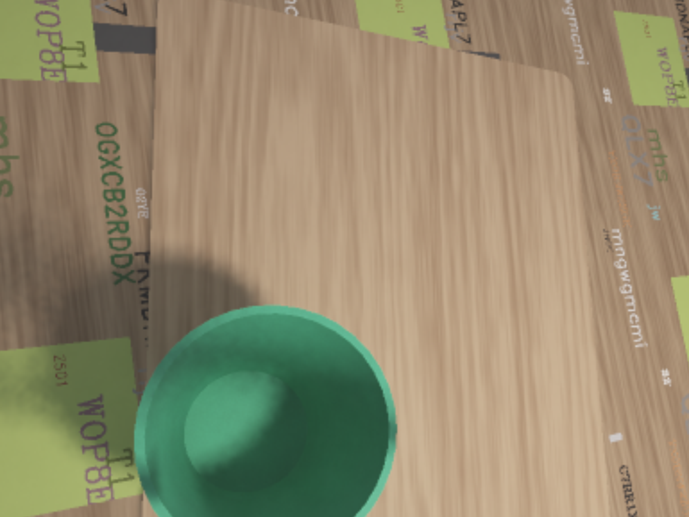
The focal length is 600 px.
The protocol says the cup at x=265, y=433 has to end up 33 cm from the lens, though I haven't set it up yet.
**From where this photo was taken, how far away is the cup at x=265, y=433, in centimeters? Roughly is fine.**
28 cm.

